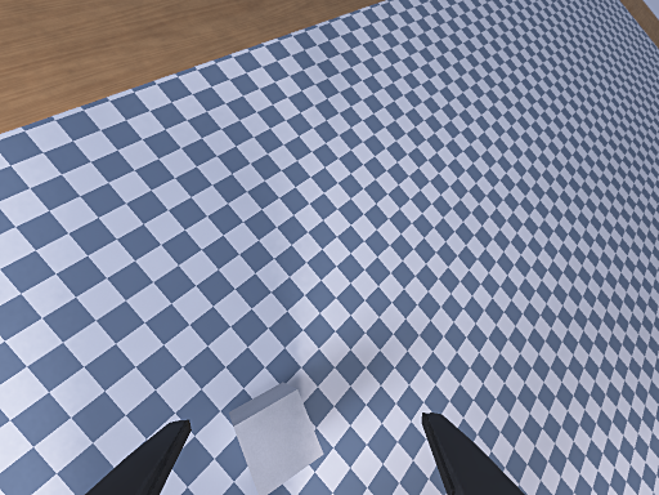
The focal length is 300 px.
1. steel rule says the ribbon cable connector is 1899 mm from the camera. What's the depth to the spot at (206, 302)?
Maybe 165 mm.
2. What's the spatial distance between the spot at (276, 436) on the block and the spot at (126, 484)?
roughly 60 mm
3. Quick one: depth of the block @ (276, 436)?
It's 132 mm away.
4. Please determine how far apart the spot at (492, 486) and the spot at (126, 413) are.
About 149 mm, straight-line.
